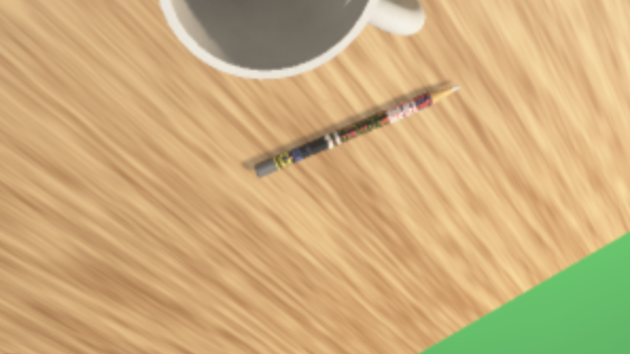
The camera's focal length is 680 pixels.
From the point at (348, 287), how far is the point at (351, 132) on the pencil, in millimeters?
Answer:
127 millimetres.
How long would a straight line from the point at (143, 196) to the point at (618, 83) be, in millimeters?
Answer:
263 millimetres.
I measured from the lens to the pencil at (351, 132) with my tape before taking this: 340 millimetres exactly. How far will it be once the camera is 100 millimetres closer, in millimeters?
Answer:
240 millimetres.
